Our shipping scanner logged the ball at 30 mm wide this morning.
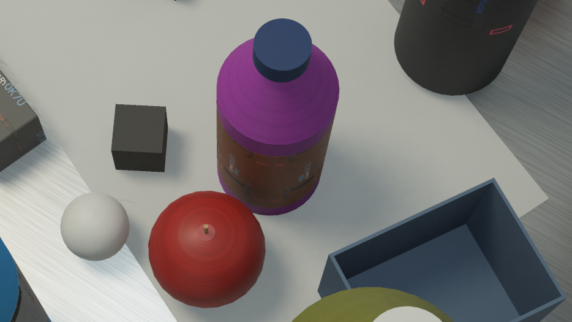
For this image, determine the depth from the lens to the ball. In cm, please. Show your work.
Real size ~ 3.0 cm (given)
Edge pixels: (66, 207), (123, 245)
Apparent size = sqrt((123 - 66)**2 + (245 - 207)**2) = 69 px
Focal length ~ 1080 px
Depth = focal length * real size / apparent size = 1080 * 3.0 / 69 = 47.0 cm
